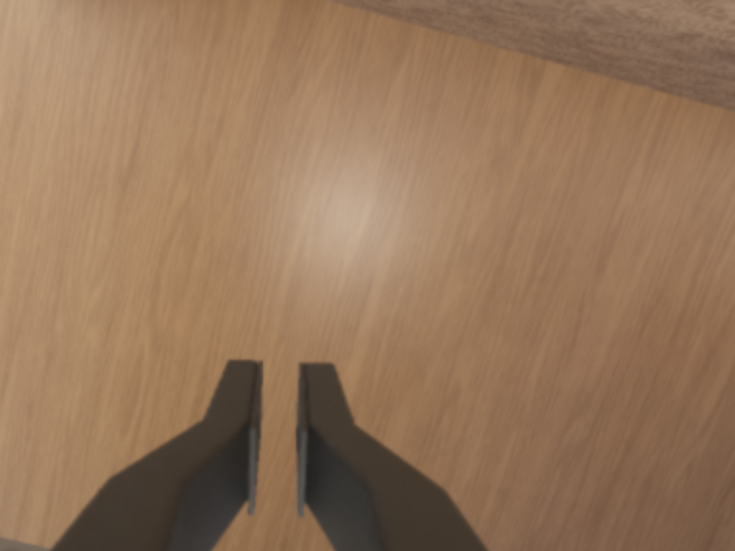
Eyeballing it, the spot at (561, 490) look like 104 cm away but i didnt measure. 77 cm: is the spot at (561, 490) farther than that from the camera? yes
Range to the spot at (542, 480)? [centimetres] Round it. 110 cm
